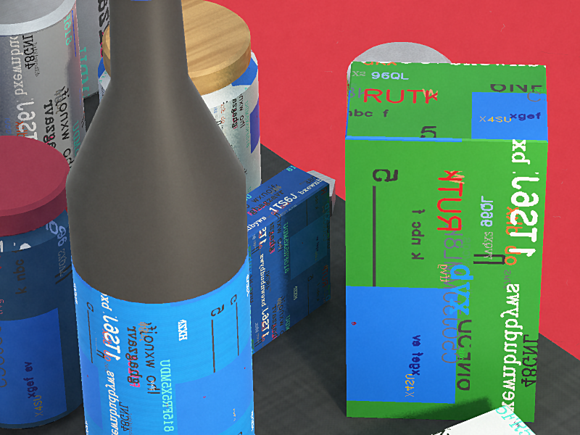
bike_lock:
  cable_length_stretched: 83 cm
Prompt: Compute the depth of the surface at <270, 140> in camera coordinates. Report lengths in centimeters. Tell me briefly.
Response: It's about 299.6 cm away.

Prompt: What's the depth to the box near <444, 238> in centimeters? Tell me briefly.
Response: It's 118.9 cm away.

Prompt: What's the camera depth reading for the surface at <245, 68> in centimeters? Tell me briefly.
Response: The surface at <245, 68> sits about 130.5 cm away.

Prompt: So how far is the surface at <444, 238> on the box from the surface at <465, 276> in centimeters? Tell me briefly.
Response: About 2.4 cm.

